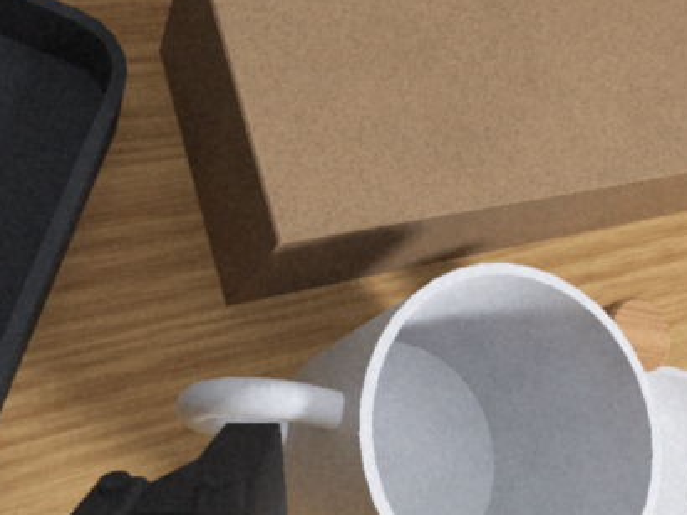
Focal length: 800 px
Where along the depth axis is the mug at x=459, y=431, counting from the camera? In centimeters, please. ~29.4 cm.
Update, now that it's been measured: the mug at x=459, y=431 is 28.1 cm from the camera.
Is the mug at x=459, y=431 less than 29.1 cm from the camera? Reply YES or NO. YES.
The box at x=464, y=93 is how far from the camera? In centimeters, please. ~24.5 cm.
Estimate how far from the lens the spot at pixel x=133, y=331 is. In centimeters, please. ~25.9 cm.
